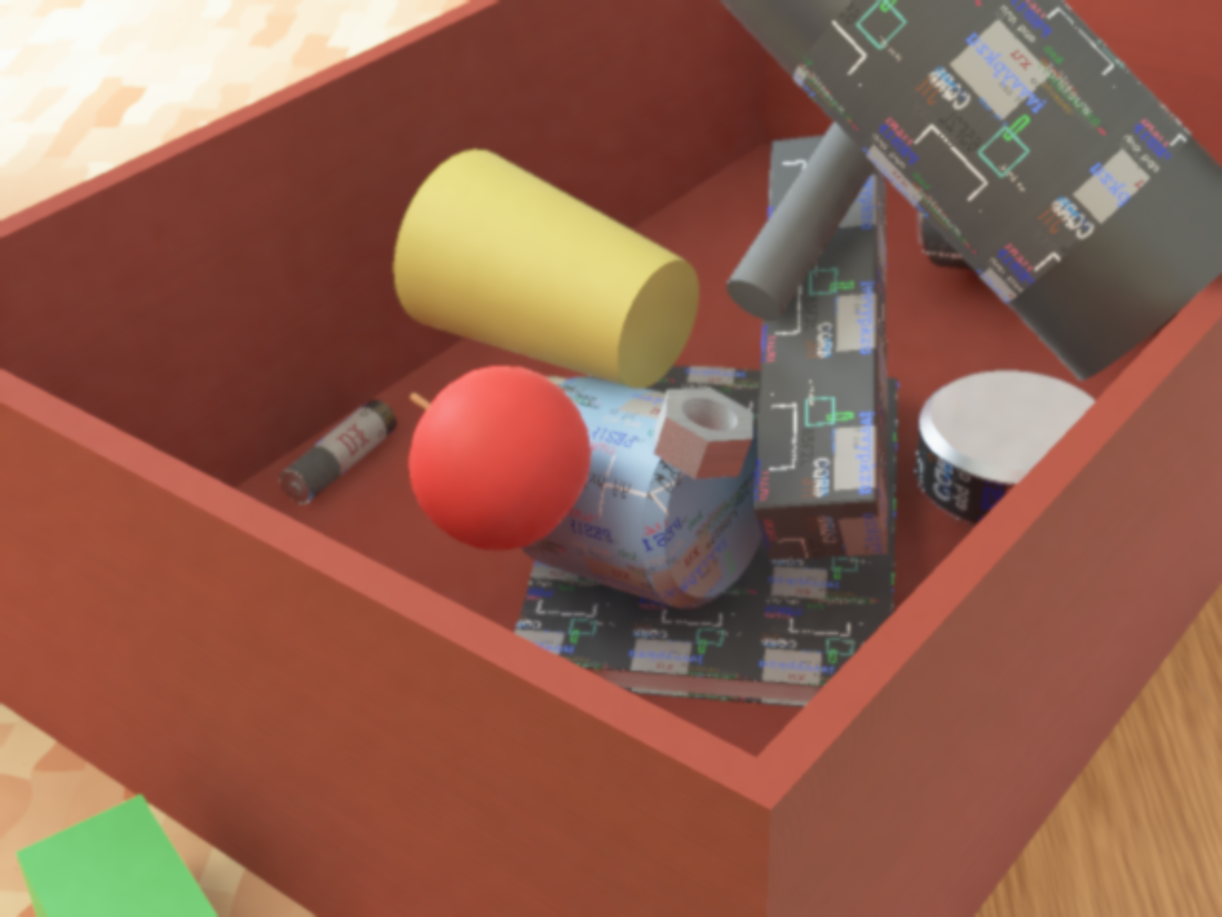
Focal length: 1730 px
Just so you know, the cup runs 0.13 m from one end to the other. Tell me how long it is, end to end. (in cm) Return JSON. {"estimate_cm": 13}
